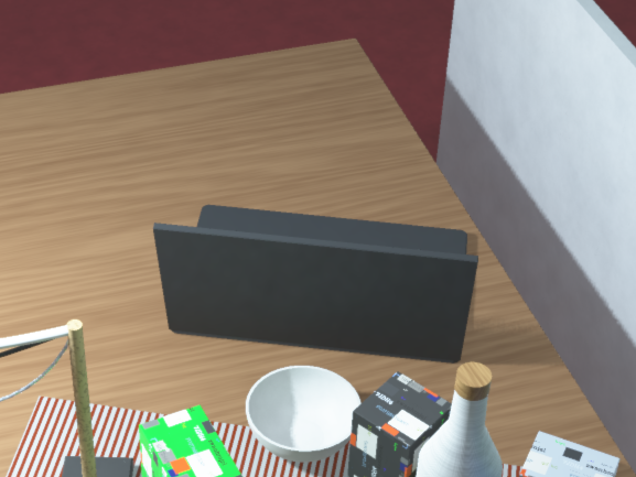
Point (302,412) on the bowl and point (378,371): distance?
about 0.4 ft
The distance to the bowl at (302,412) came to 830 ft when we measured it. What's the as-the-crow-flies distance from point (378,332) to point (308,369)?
about 0.3 ft
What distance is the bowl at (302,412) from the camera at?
I think there's been a mix-up: it looks like 5.3 ft, not 830 ft.
